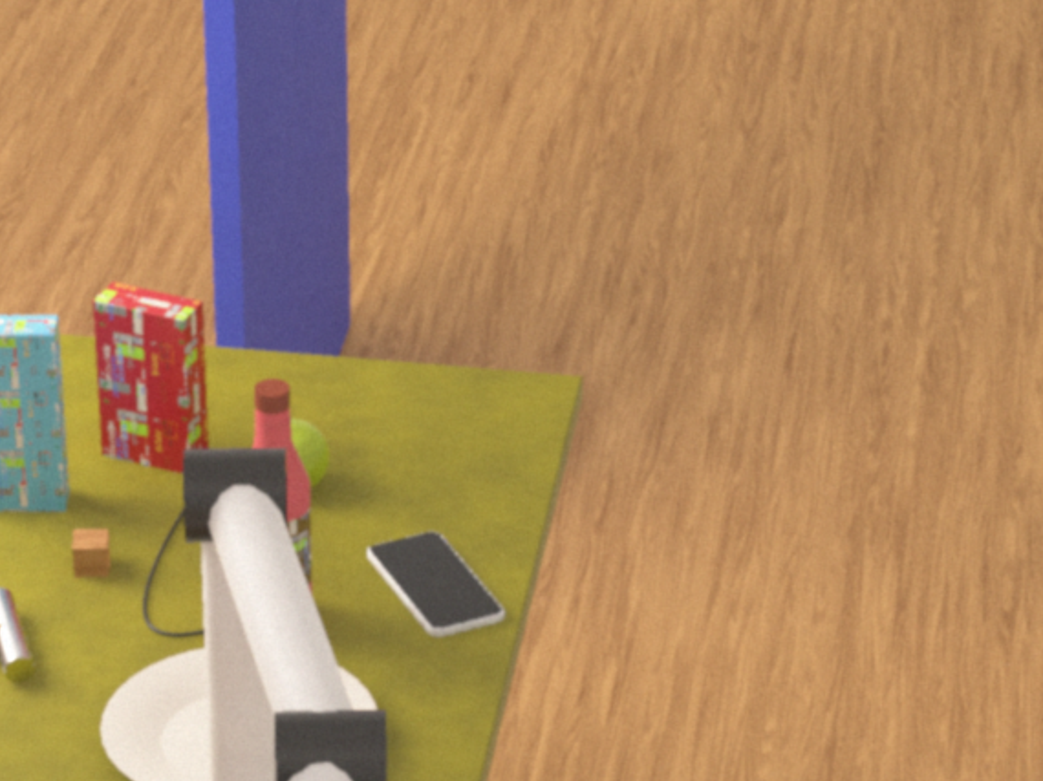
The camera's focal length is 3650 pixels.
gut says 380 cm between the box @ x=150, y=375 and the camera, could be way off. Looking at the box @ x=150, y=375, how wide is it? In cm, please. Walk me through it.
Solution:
Depth ≈ 335.4 cm
Edges: (98, 379), (206, 375)
Size in the image = √((206 − 98)² + (379 − 375)²) = 108 px
Physical size = depth × size in the image ÷ focal length = 335.4 × 108 ÷ 3650 = 9.9 cm
